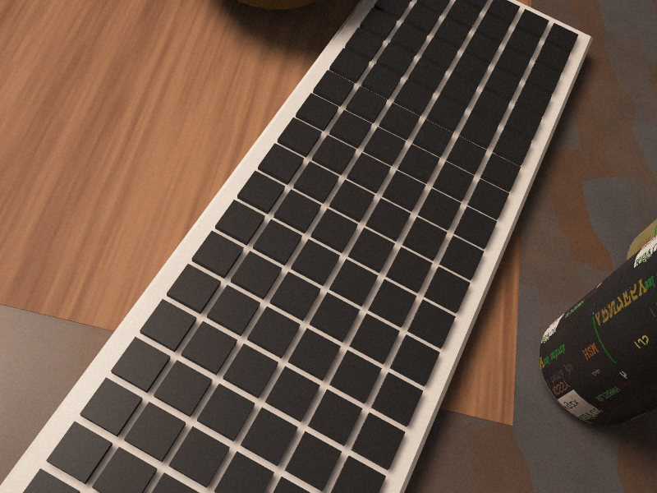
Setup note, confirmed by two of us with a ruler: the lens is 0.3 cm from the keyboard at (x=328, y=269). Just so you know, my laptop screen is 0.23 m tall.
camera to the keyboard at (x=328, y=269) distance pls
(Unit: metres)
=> I think there's been a mix-up: it looks like 0.296 m, not 0.3 cm.
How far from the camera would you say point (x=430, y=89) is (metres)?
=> Around 0.362 m.
